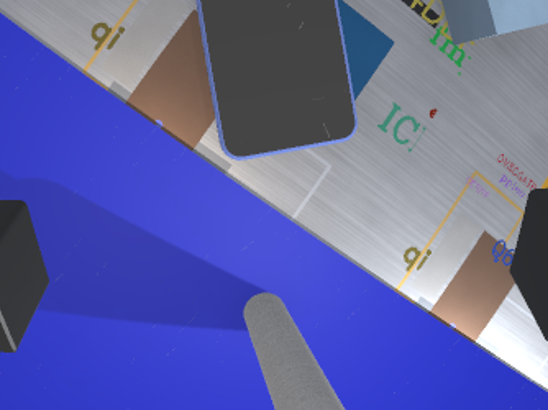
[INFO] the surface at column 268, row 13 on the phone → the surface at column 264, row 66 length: 0.028 m
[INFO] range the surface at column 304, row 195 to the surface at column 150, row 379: 0.968 m
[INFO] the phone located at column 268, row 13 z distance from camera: 0.273 m
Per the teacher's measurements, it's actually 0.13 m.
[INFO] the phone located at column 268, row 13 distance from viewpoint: 0.13 m
